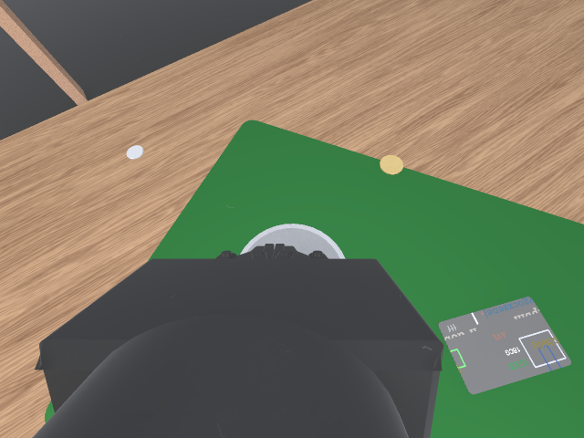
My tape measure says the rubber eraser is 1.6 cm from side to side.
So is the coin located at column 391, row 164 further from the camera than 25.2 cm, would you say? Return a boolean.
True

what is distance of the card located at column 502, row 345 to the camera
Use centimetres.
Around 22 cm

